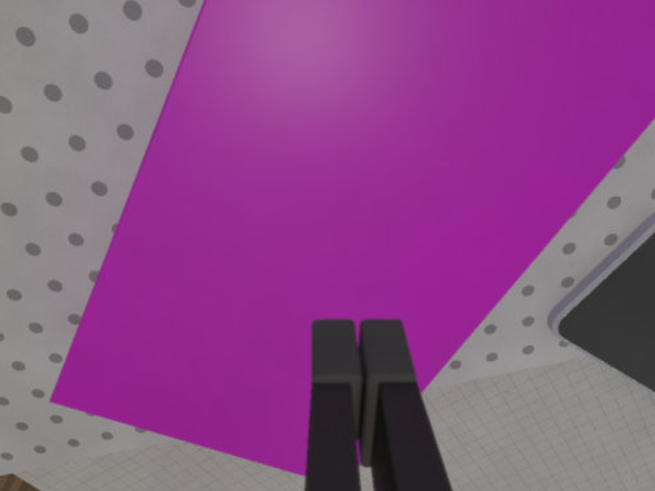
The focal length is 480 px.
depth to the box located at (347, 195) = 15.1 cm.
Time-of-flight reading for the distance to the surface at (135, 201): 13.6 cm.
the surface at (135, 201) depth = 13.6 cm.
